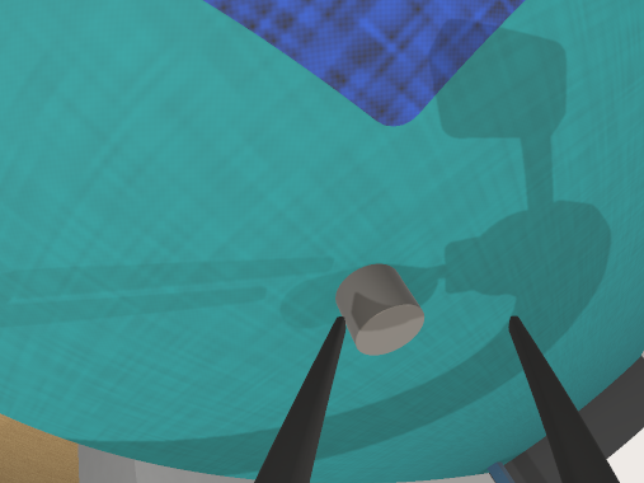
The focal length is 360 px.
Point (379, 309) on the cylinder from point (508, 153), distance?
9.1 cm
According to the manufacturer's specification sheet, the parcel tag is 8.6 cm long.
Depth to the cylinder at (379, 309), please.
Its depth is about 14.3 cm.
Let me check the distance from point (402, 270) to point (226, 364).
I get 10.2 cm.
